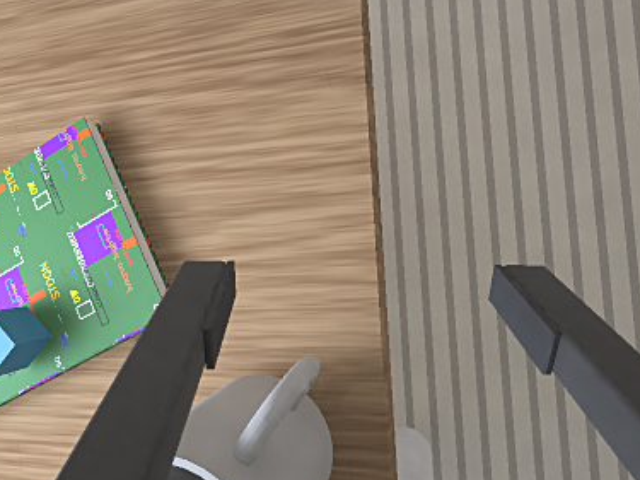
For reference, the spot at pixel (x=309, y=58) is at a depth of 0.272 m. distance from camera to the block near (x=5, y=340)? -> Approx. 0.264 m
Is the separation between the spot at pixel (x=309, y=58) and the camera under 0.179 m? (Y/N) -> N
